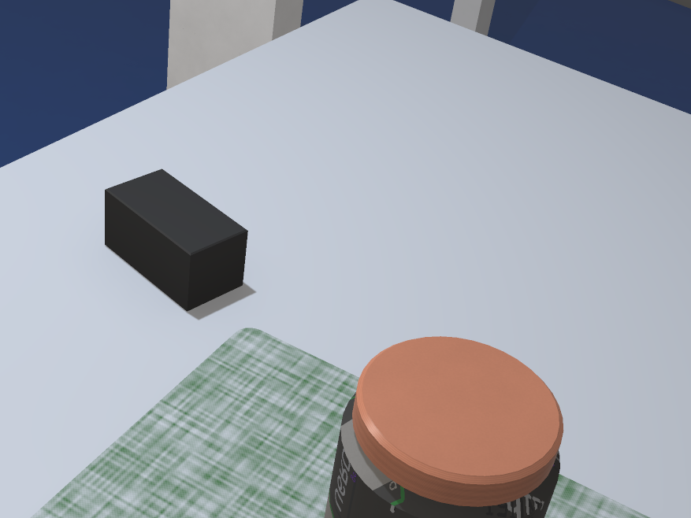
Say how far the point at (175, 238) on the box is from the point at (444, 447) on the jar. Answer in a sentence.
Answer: In the real scene, the point at (175, 238) on the box and the point at (444, 447) on the jar are separated by 24.7cm, point to point.
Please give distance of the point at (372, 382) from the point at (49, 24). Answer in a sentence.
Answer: Measured in 3D, the distance from the point at (372, 382) to the point at (49, 24) is 209.8cm.
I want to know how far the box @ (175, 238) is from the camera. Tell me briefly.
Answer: The box @ (175, 238) sits 57.2cm from the camera.
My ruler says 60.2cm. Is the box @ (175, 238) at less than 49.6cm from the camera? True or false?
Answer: false
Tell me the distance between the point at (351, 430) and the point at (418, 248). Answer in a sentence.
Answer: Measured in 3D, the distance from the point at (351, 430) to the point at (418, 248) is 29.5cm.
